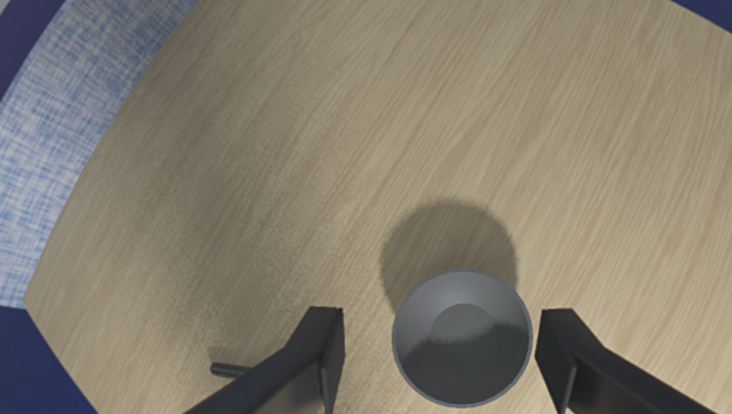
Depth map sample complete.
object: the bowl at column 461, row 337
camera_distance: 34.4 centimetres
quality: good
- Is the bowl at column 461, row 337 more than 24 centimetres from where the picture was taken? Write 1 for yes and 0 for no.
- 1
